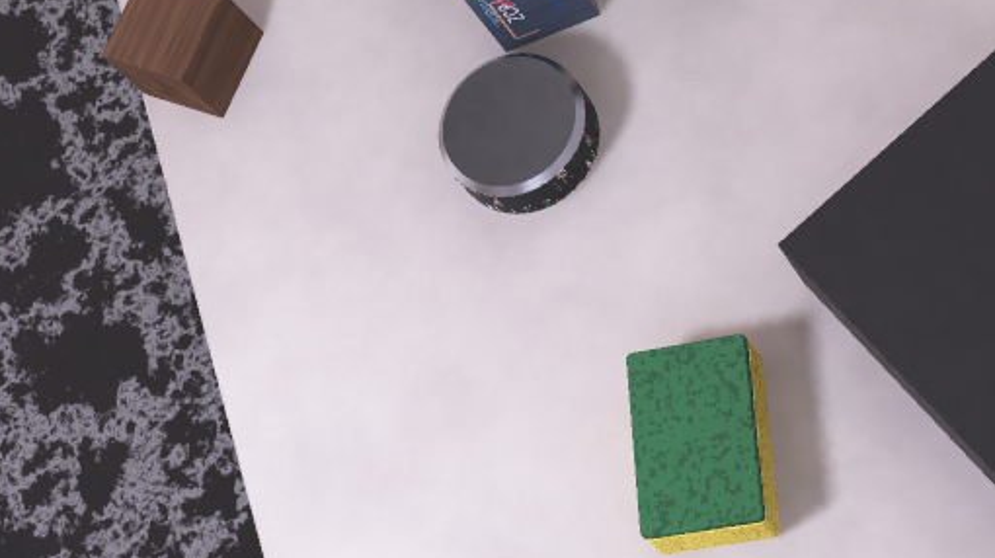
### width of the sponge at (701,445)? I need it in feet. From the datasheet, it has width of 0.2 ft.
0.2 ft

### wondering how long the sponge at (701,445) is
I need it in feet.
0.3 ft

